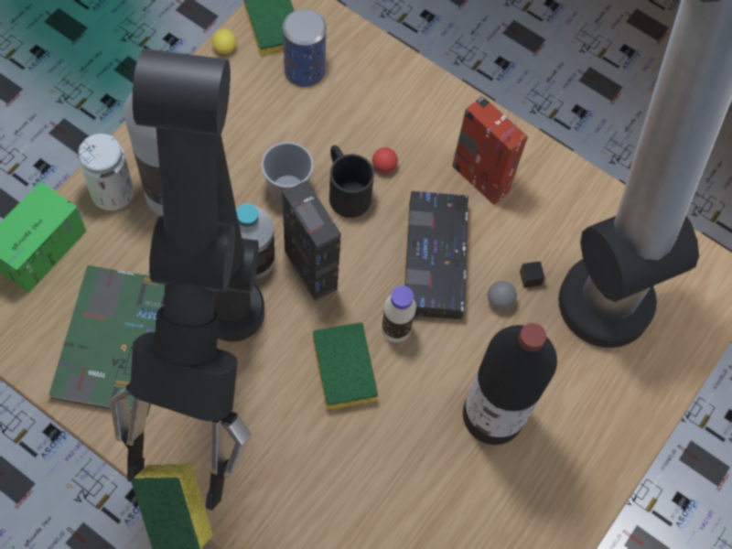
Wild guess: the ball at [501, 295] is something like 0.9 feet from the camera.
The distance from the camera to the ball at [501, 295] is 5.4 feet.
